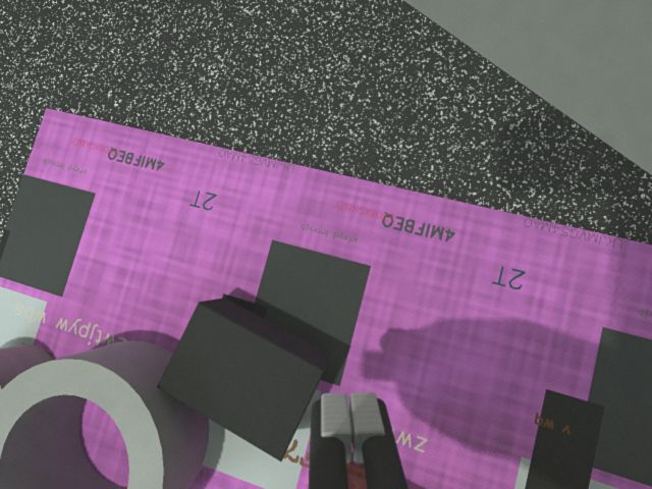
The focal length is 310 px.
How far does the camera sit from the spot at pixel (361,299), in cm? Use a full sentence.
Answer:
The distance between the lens and the spot at pixel (361,299) is 20.2 cm.
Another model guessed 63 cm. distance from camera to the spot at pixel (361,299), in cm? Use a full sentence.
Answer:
The depth of the spot at pixel (361,299) is 20.2 cm.
